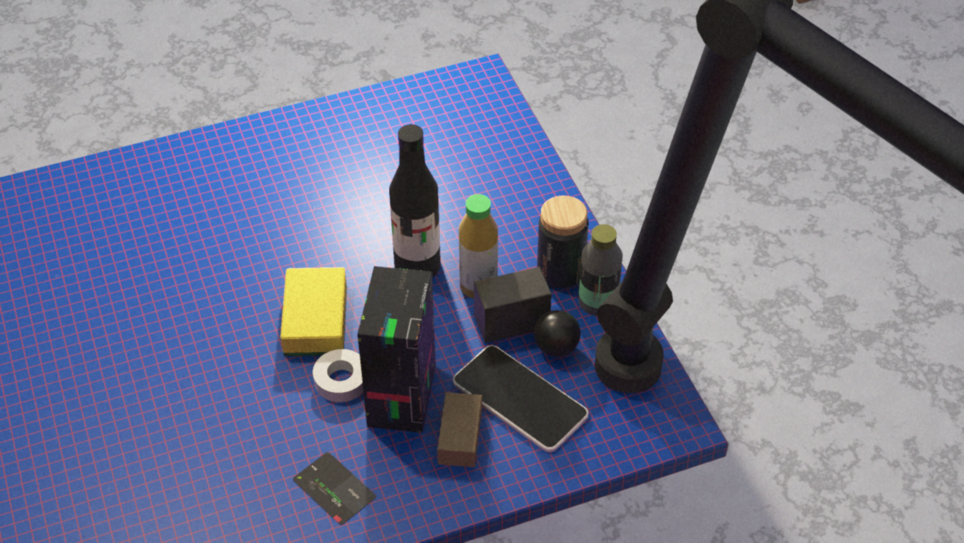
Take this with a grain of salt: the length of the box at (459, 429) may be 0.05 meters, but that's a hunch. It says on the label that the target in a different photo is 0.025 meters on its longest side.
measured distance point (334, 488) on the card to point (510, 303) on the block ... 0.3 meters
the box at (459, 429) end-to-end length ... 0.09 meters
